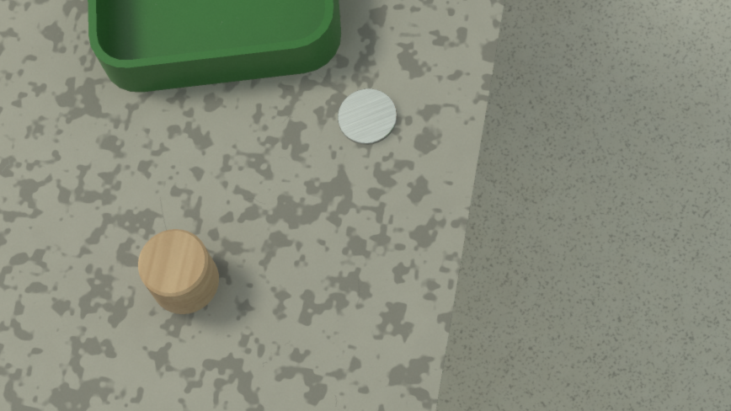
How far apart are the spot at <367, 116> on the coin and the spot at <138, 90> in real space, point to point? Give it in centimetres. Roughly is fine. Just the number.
10
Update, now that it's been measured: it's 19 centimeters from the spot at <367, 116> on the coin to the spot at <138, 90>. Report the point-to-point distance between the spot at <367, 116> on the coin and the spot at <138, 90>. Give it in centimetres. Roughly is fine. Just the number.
19
